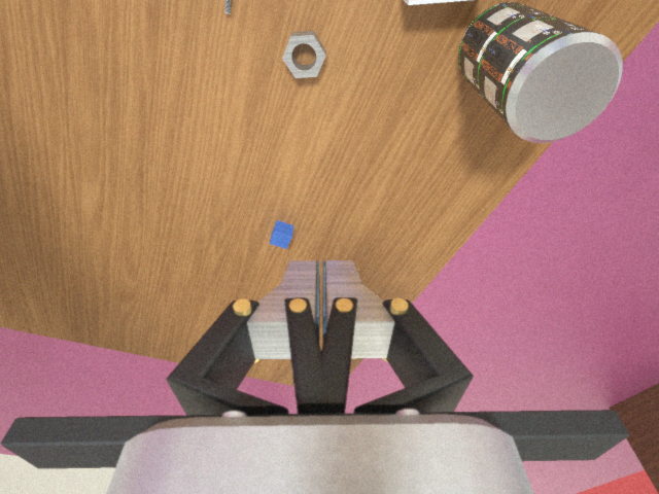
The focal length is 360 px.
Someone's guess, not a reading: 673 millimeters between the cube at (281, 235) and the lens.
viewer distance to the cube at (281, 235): 423 millimeters
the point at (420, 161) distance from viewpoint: 384 millimeters
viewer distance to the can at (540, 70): 211 millimeters
